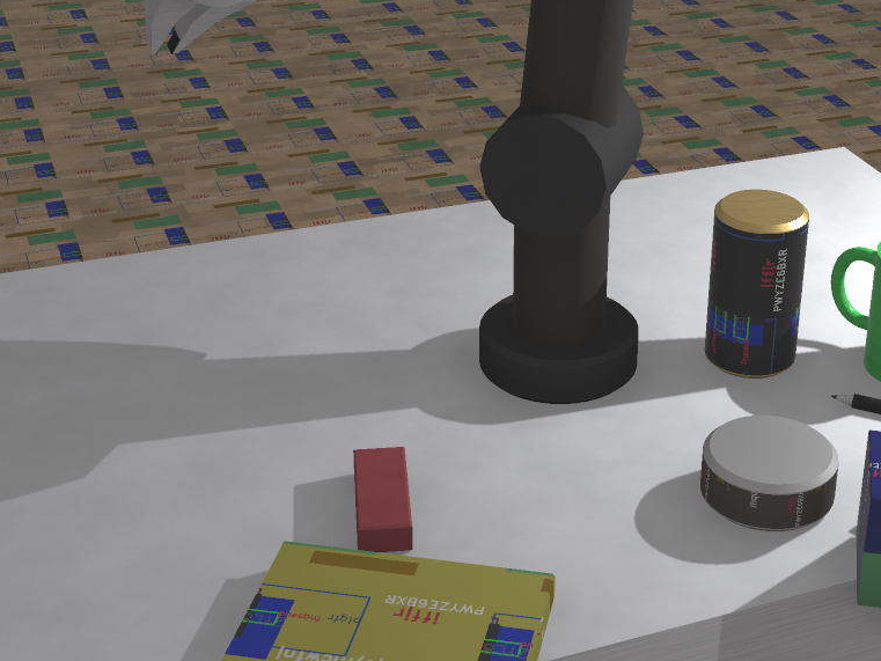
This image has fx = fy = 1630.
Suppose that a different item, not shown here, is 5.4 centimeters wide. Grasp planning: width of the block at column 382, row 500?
3.2 centimeters
